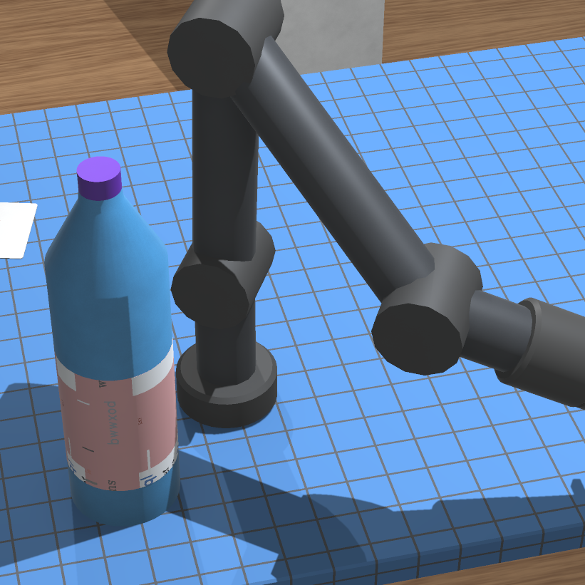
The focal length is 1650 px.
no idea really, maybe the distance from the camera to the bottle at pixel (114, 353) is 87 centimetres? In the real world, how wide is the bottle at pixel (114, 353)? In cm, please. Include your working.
Distance ~ 119.5 cm
Edges: (54, 347), (172, 334)
Size in the image = sqrt((172 - 54)**2 + (347 - 334)**2) = 119 px
True size = distance * size in the image / focal length = 119.5 * 119 / 1650 = 8.6 cm
